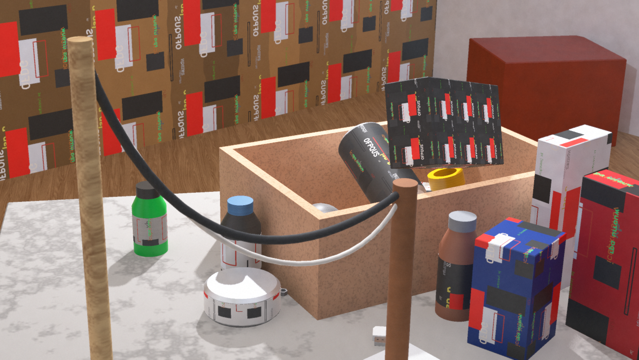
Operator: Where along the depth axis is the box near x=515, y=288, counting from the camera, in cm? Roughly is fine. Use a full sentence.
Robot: The distance from the camera to the box near x=515, y=288 is 100 centimetres.
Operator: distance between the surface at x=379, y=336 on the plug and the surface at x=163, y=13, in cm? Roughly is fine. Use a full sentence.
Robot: Measured point to point, the surface at x=379, y=336 on the plug and the surface at x=163, y=13 are 286 centimetres apart.
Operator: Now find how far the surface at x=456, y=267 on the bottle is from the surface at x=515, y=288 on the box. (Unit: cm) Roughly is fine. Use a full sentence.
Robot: As the crow flies, the surface at x=515, y=288 on the box to the surface at x=456, y=267 on the bottle is 9 centimetres.
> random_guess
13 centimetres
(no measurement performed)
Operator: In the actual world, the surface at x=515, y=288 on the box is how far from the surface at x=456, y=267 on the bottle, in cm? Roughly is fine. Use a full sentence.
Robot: The segment joining the surface at x=515, y=288 on the box and the surface at x=456, y=267 on the bottle has a length of 9 centimetres.
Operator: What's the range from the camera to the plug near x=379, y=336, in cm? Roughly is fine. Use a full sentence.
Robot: Measured from the camera, the plug near x=379, y=336 is 106 centimetres away.
